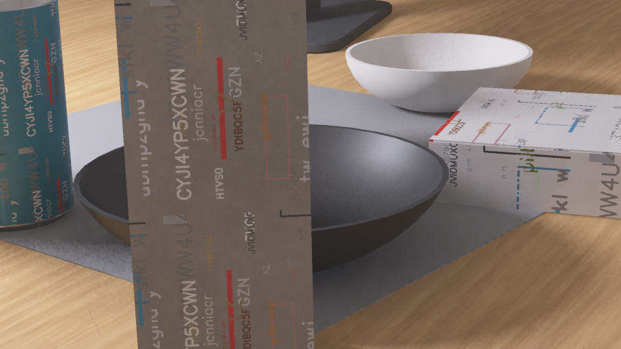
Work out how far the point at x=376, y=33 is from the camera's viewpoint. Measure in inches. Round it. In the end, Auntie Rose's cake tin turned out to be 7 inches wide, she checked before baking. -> 46
